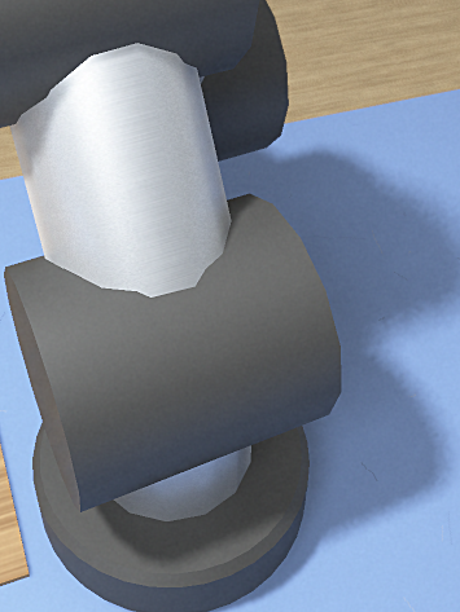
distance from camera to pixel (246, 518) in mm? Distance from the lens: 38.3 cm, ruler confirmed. 383 millimetres
